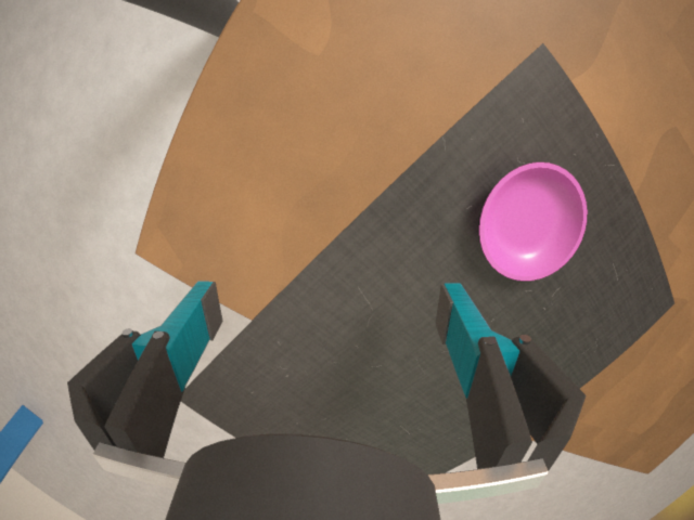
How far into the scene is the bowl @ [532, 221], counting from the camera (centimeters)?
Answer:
20.6
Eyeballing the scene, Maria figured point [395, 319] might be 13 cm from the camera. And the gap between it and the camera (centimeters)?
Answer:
24.4
